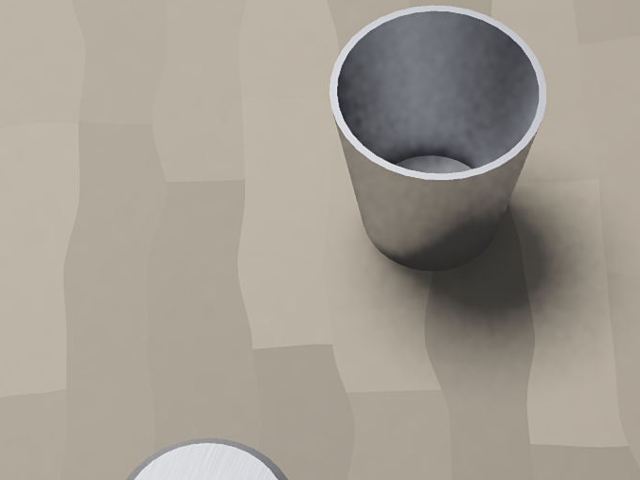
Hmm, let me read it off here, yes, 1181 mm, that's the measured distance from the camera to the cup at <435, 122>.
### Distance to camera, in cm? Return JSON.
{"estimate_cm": 118.1}

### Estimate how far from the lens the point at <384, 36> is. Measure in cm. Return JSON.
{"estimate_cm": 111.7}

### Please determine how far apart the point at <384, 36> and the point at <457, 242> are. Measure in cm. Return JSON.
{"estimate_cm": 12.7}

